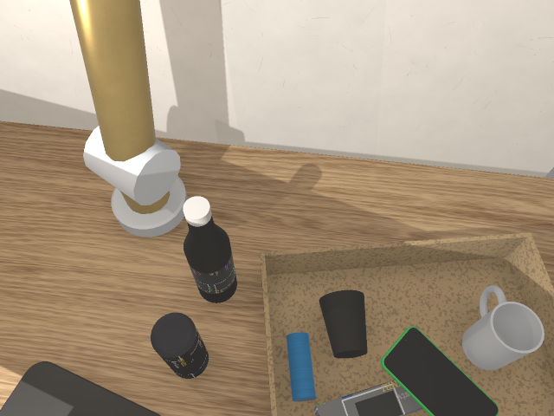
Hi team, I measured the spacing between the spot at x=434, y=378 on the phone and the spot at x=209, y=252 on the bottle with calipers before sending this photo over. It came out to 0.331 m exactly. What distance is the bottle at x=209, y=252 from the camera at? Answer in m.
0.559 m
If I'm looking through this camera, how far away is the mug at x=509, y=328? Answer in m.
0.638 m
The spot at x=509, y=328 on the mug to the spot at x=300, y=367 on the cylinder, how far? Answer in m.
0.298 m
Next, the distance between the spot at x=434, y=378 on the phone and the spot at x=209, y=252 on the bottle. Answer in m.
0.331 m
